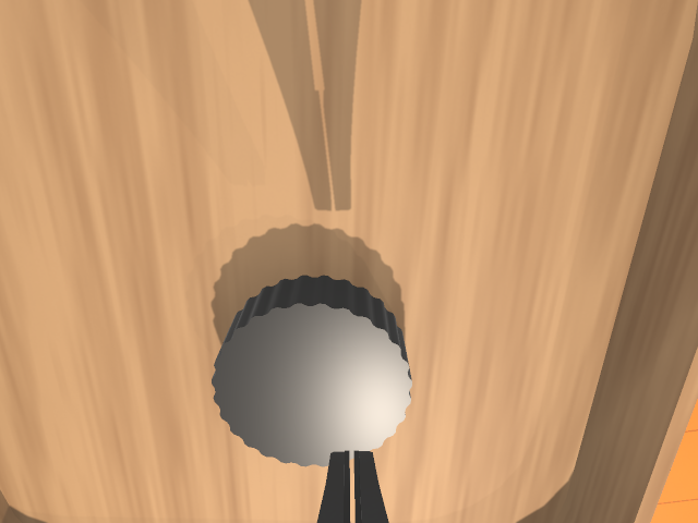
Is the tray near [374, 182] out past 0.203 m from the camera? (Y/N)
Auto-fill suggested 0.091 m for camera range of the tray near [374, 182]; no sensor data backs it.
N
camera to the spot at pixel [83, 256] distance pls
roughly 0.145 m
